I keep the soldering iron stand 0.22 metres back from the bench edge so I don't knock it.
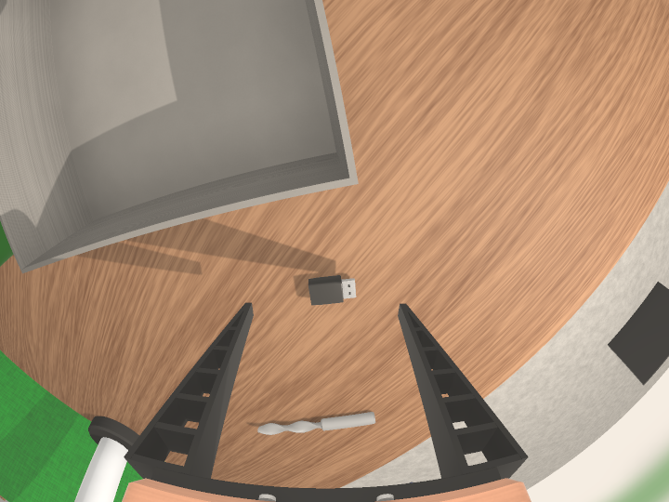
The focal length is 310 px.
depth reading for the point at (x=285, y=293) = 0.22 metres
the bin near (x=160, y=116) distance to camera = 0.16 metres
